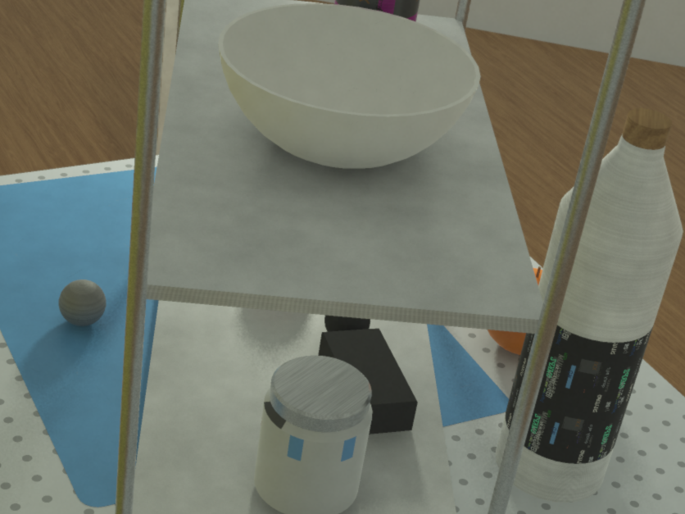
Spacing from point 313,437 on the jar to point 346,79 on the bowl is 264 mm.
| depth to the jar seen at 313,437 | 904 mm |
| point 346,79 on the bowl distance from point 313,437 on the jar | 264 mm |
